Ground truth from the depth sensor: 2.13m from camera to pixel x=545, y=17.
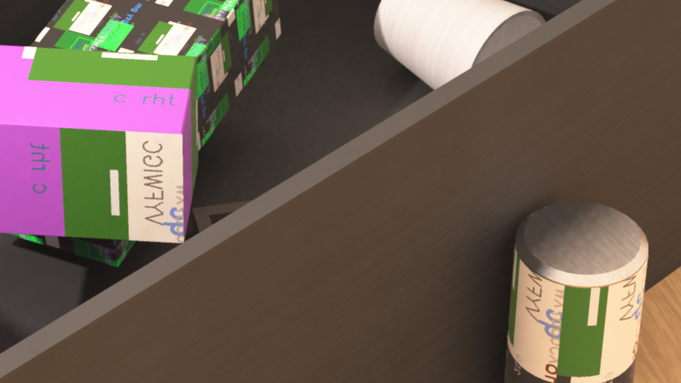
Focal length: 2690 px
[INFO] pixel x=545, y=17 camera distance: 2.13m
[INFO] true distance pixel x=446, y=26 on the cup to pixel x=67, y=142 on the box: 0.41m
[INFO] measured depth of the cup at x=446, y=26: 2.02m
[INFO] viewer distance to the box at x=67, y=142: 1.71m
